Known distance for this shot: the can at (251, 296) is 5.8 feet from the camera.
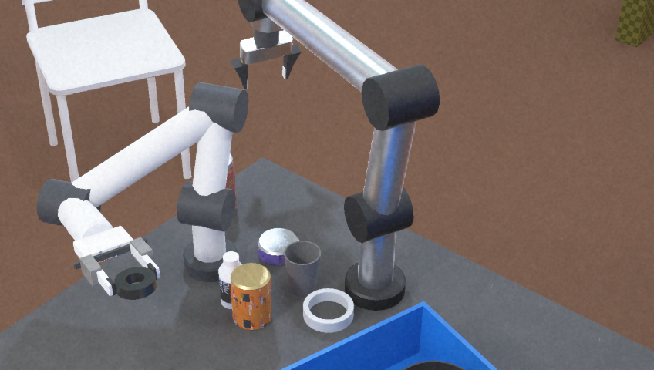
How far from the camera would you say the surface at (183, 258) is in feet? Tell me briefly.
Depth: 6.3 feet.
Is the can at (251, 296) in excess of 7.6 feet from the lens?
No
